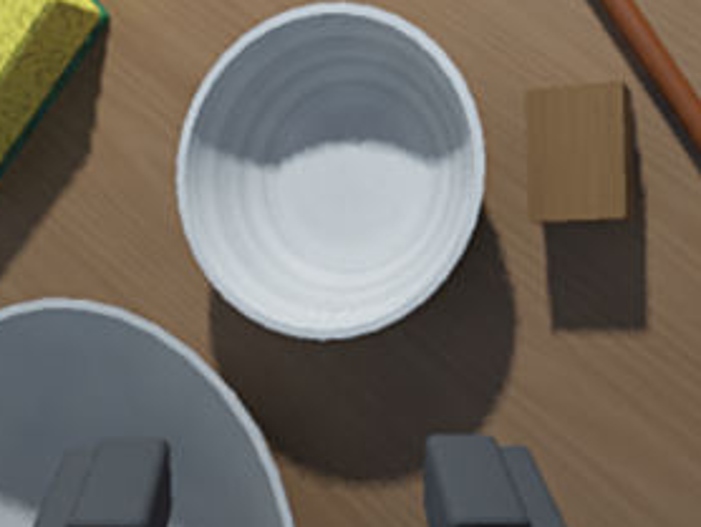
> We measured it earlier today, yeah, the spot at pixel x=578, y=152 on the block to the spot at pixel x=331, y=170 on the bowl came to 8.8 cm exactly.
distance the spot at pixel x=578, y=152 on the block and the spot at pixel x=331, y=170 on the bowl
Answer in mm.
88
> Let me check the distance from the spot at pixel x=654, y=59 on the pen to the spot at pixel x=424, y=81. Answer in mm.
69
